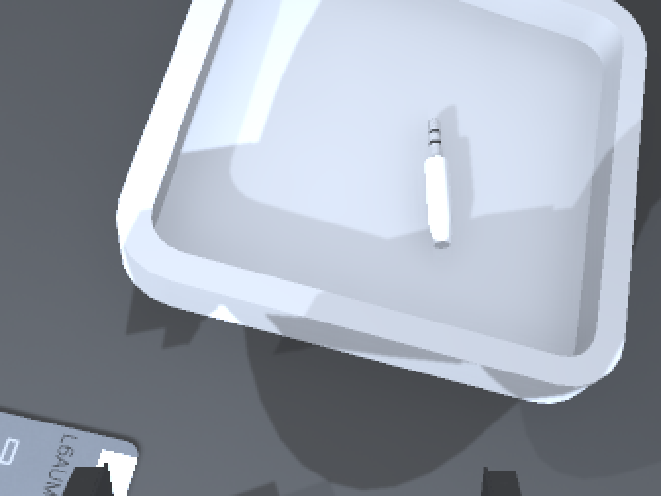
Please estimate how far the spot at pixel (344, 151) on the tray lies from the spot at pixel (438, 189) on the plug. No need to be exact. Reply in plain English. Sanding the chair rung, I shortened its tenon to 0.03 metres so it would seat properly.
The segment joining the spot at pixel (344, 151) on the tray and the spot at pixel (438, 189) on the plug has a length of 0.03 metres.

